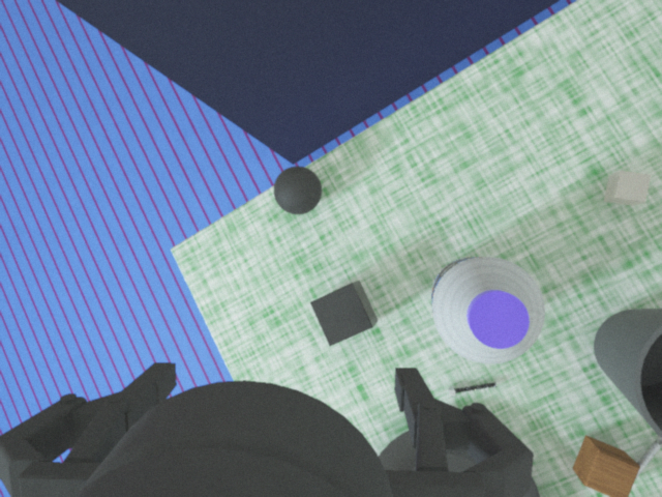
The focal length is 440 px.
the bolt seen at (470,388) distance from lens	365 mm.
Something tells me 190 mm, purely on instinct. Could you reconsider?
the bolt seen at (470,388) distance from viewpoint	365 mm.
